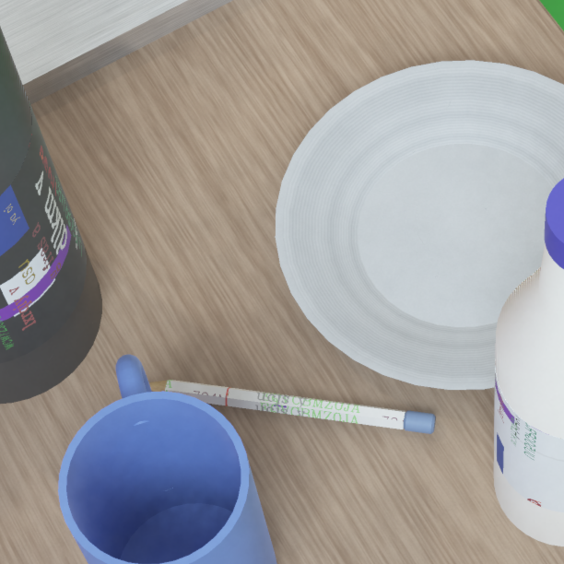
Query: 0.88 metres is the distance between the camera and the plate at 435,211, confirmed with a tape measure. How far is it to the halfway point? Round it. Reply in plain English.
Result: Going by the figure you gave, it's 0.44 metres.
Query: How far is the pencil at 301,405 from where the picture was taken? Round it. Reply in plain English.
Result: The camera is 0.84 metres from the pencil at 301,405.
